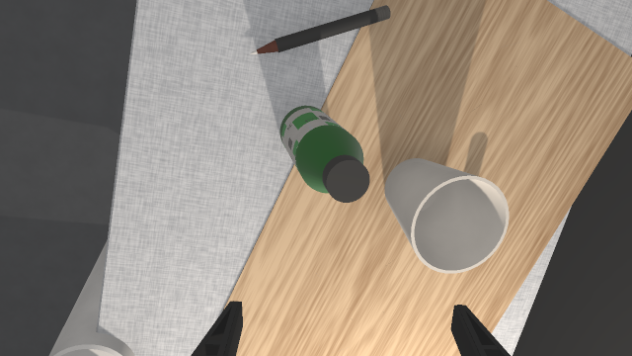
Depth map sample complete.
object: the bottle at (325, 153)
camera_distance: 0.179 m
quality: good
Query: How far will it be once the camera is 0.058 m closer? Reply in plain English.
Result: Going by the figure you gave, it's 0.121 m.
